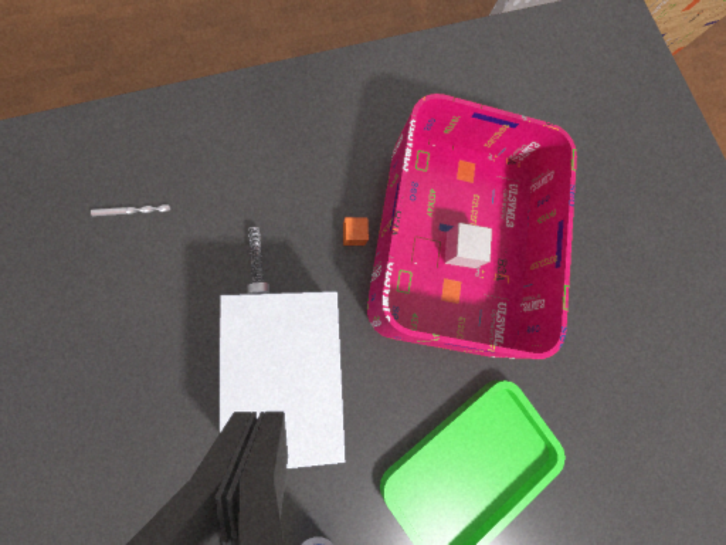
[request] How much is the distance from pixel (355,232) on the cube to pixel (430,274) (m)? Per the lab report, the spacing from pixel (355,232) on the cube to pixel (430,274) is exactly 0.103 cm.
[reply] 0.103 cm can't be right. It looks like about 0.103 m.
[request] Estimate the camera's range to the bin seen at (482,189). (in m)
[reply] 0.508 m
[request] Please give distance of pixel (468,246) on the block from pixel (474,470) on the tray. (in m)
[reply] 0.244 m
